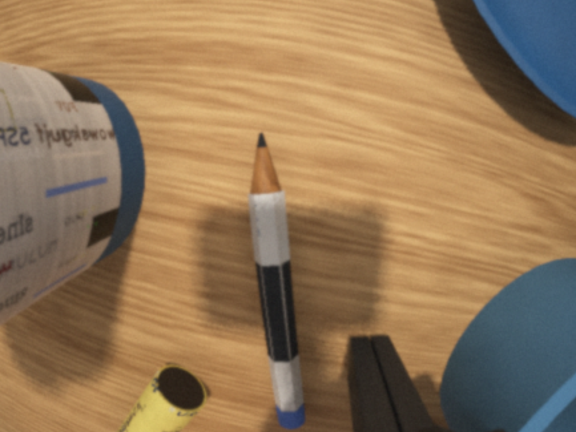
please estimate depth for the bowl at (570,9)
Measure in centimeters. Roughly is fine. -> about 7cm
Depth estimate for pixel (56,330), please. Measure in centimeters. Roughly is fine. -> about 12cm
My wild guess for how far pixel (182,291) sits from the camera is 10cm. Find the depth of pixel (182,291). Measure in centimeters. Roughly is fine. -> about 11cm
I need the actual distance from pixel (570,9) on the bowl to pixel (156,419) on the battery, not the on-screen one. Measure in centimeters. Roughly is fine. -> about 21cm
